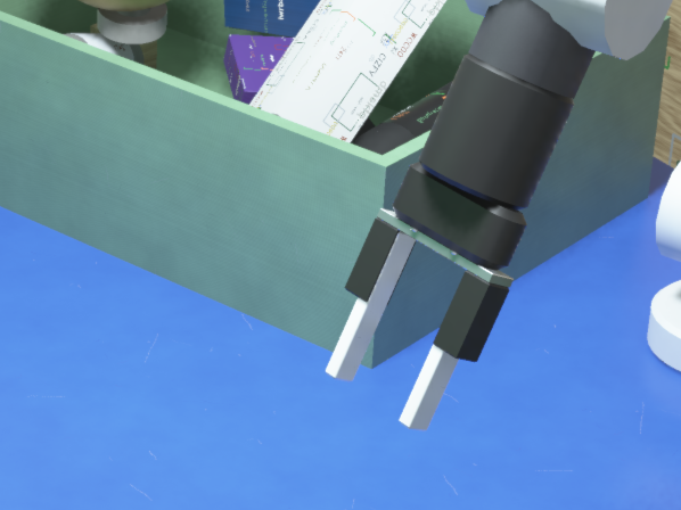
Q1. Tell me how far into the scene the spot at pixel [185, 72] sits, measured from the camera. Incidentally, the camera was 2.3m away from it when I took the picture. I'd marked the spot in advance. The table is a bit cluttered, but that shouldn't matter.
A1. 2.3m

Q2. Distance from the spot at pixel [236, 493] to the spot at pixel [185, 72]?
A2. 0.71m

